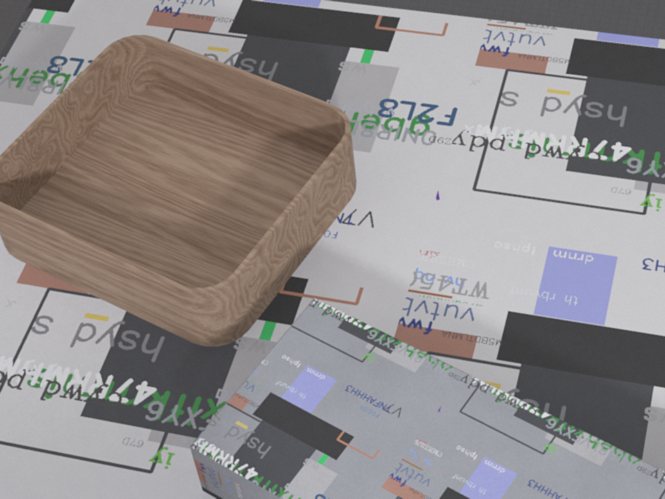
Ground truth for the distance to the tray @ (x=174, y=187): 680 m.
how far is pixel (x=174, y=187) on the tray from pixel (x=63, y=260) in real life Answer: approximately 68 millimetres
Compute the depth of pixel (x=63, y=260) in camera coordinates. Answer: approximately 638 millimetres
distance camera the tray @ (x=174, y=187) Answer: About 679 millimetres, going by the photo. Is 680 m a typo?
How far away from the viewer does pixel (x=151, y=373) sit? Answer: approximately 617 millimetres
